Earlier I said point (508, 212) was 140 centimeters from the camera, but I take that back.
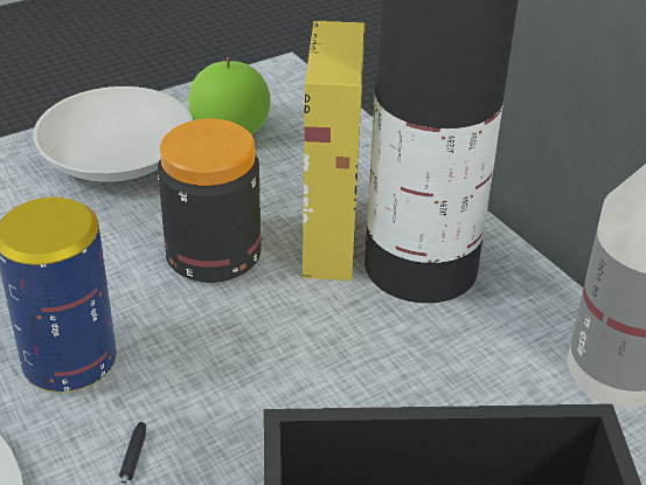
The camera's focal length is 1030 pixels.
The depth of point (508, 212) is 125.4 centimeters.
